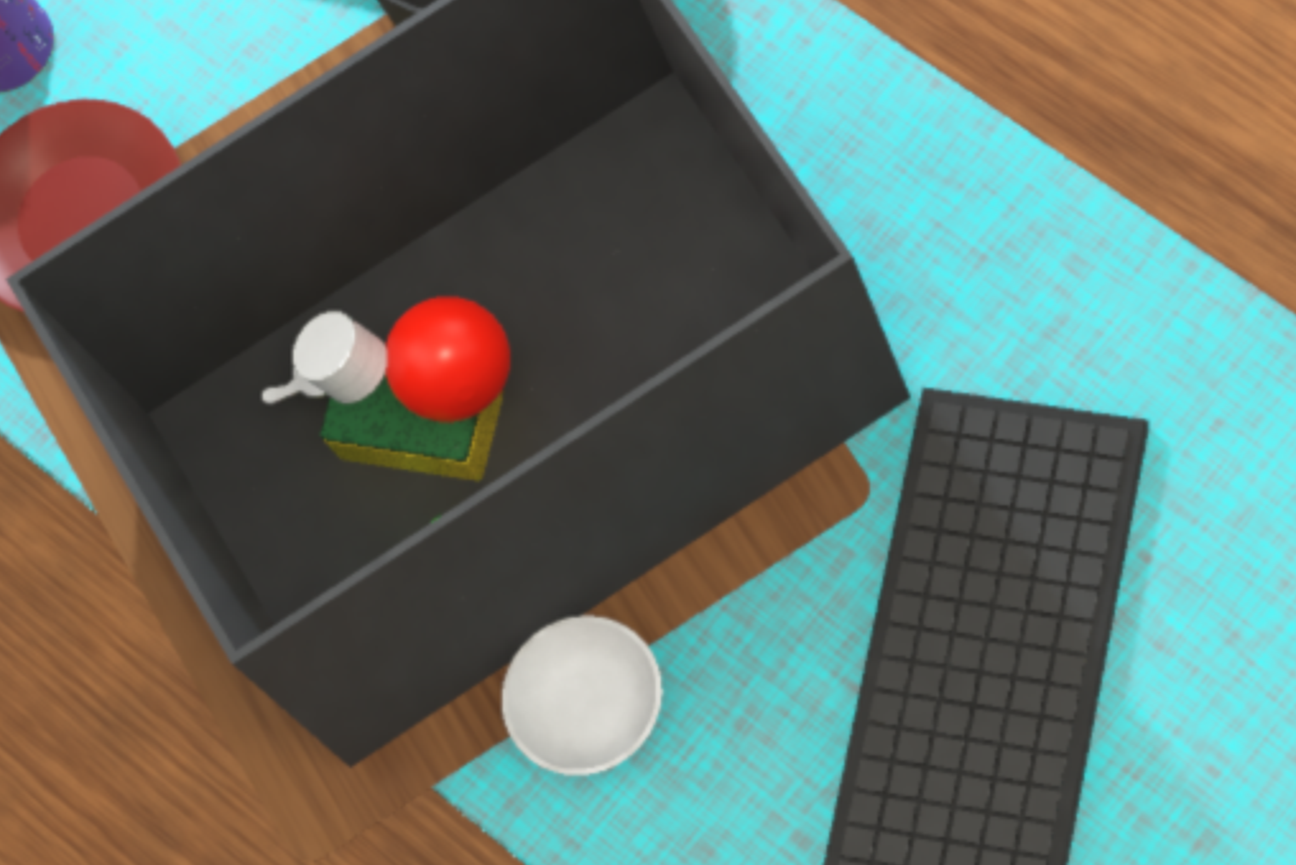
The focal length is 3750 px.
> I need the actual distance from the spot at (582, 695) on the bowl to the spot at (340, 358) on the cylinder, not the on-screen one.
~0.8 ft
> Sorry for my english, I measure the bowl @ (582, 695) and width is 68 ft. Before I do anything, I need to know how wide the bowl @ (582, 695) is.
Roughly 0.3 ft. The 68 ft figure must have the wrong number or unit.
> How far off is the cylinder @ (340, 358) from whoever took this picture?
~6.8 ft
